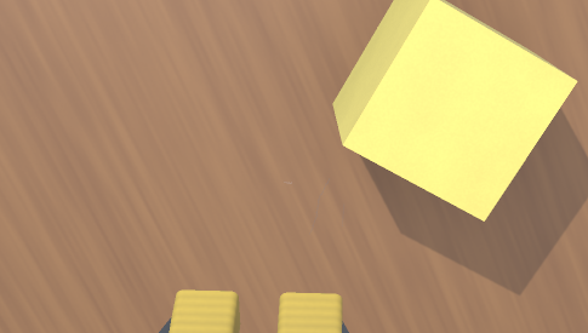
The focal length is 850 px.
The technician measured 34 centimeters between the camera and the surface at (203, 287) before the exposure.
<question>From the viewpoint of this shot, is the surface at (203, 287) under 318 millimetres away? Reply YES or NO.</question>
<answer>NO</answer>
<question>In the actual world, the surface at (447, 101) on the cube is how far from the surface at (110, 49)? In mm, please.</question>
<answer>It comes to 126 millimetres.</answer>
